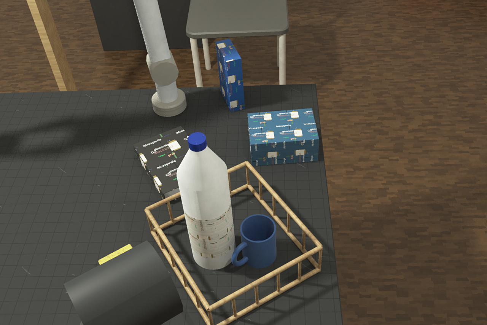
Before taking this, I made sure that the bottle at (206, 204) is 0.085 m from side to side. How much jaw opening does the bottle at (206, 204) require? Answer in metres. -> 0.085 m.
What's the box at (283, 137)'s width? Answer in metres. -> About 0.154 m.
